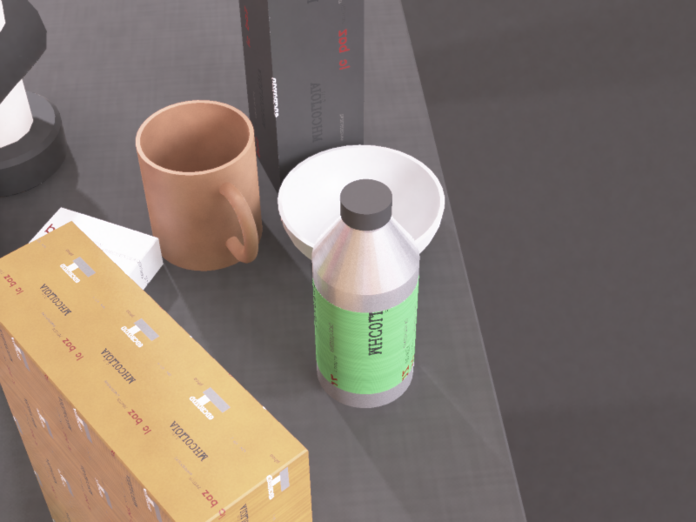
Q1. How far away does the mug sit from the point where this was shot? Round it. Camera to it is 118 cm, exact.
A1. The stated value is 118 cm.

